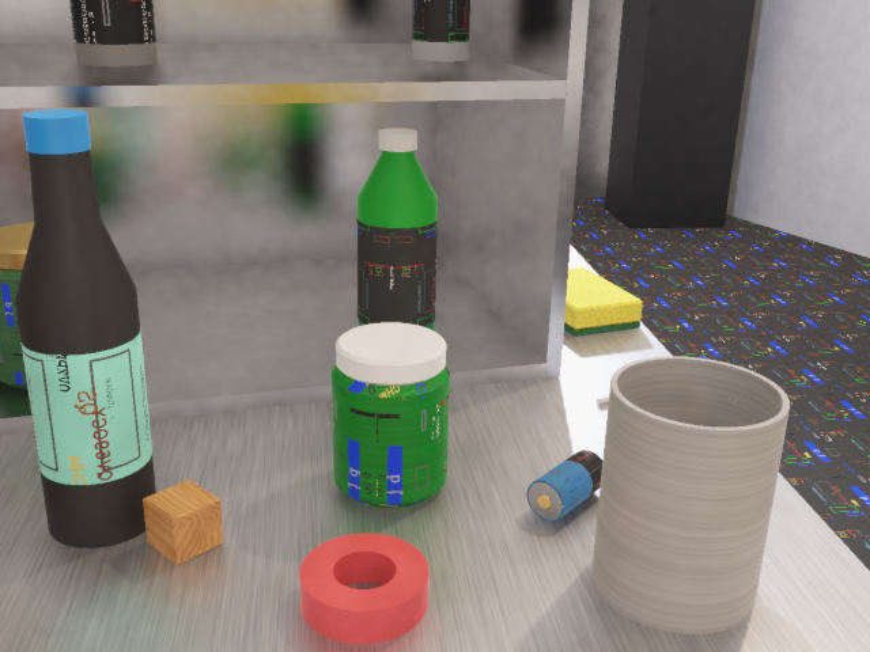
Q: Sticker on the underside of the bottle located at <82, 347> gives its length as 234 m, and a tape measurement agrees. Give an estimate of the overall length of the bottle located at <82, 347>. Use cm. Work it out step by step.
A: 234 m can't be right, so I'll go by the picture.
Distance from the camera ≈ 48.6 cm
Edges: (49, 110), (111, 544)
Apparent span = √((111 - 49)² + (544 - 110)²) = 438 px
Focal length ≈ 940 px
Actual span = distance from the camera · apparent span / focal length = 48.6 · 438 / 940 = 22.6 cm
